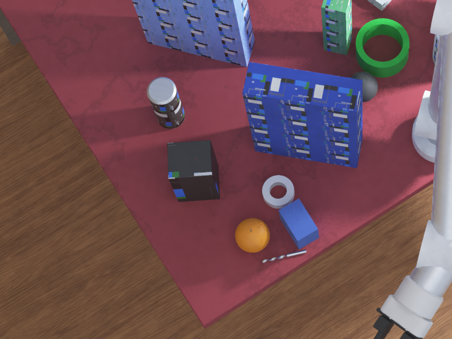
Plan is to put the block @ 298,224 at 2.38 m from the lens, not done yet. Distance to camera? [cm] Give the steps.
Actual size ≈ 4.8 cm
Opposite edges: (287, 231), (310, 217)
Apparent size = sqrt((310 - 287)^2 + (231 - 217)^2) = 27 px
Focal length ≈ 1360 px
Distance from the camera = focal length * actual size / apparent size = 1360 * 4.8 / 27 = 241.8 cm
